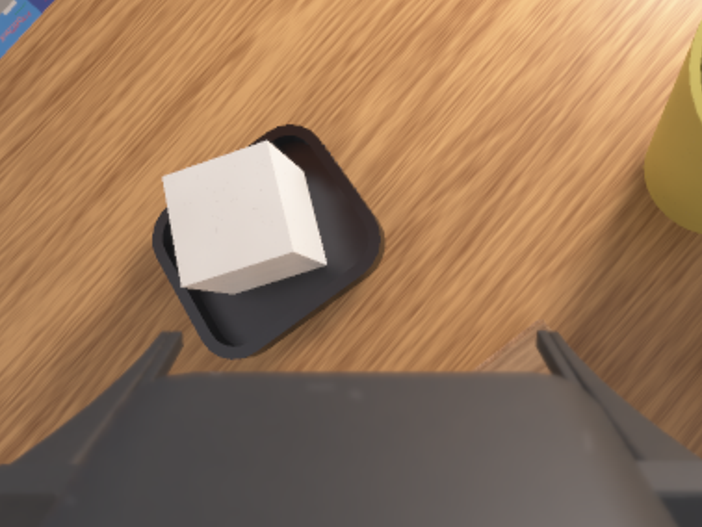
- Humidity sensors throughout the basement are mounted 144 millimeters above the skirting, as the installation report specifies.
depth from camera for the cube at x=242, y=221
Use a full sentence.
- Relative to the camera, the cube at x=242, y=221 sits at a depth of 239 millimeters.
